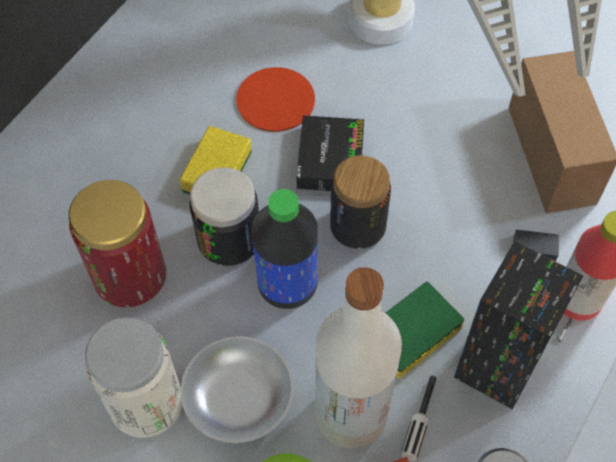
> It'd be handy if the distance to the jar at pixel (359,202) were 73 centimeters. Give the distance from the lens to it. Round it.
103 centimeters
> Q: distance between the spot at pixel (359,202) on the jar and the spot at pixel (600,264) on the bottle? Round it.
25 centimeters
